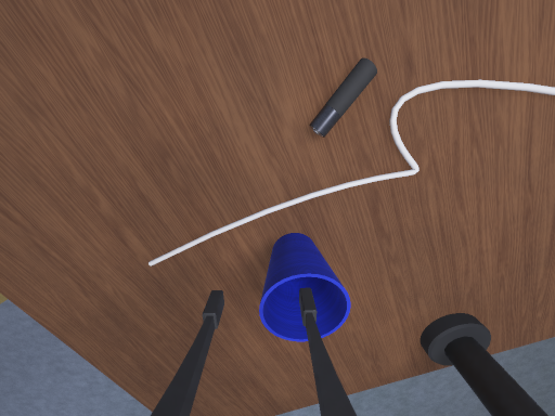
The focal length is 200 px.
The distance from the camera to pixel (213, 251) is 0.241 meters.
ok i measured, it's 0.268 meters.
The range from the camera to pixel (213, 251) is 0.268 meters.
